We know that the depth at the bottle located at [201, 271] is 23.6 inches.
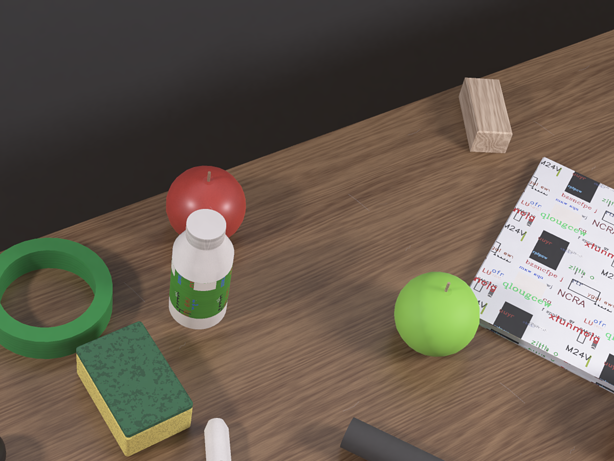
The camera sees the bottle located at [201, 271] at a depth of 23.6 inches.
